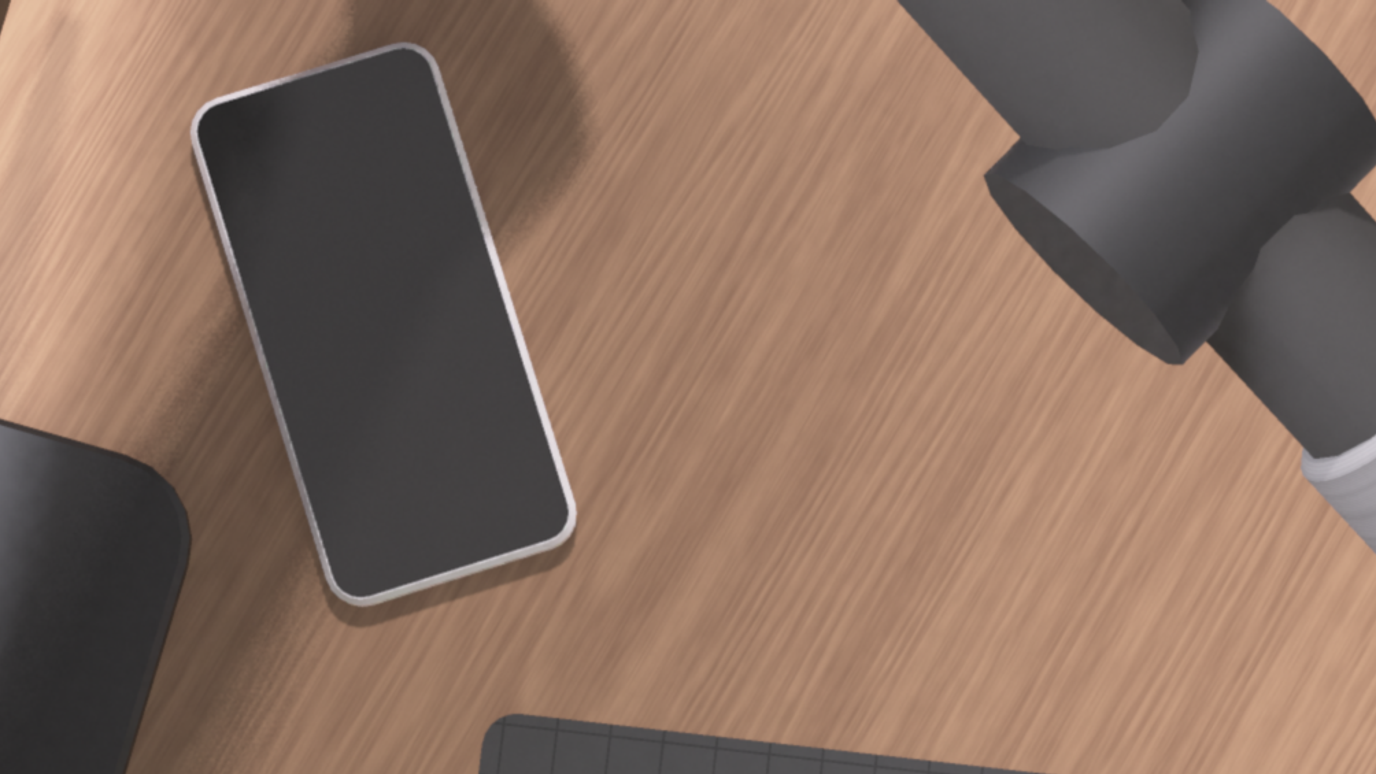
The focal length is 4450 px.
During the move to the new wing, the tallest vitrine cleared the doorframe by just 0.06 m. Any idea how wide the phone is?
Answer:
About 0.07 m.
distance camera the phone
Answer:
About 1.27 m.
